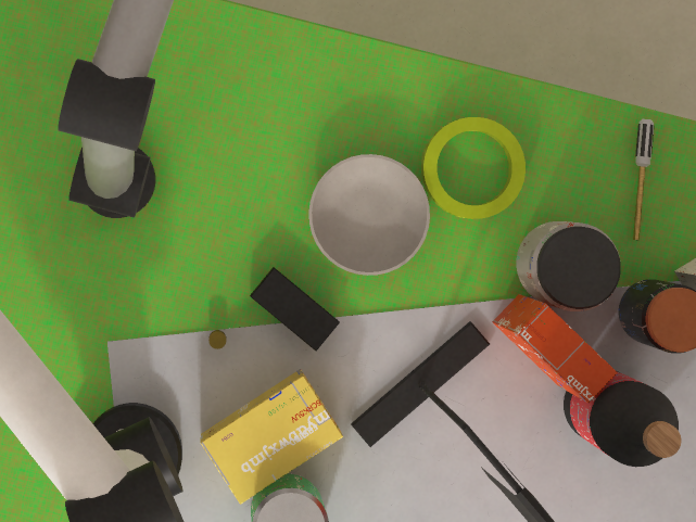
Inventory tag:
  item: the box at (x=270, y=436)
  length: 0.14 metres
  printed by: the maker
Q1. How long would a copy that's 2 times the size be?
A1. 0.28 metres

